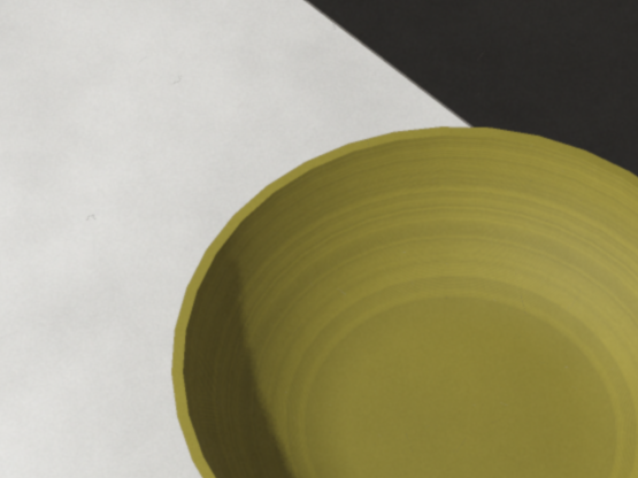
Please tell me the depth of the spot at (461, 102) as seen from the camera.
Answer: It's roughly 1.756 m from the lens.
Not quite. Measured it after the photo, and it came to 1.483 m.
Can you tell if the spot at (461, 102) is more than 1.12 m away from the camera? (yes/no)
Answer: Yes
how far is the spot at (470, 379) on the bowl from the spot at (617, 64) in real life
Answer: 0.969 m
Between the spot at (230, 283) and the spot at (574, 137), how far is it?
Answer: Straight line: 0.942 m.
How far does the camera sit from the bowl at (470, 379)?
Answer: It's 0.556 m away.
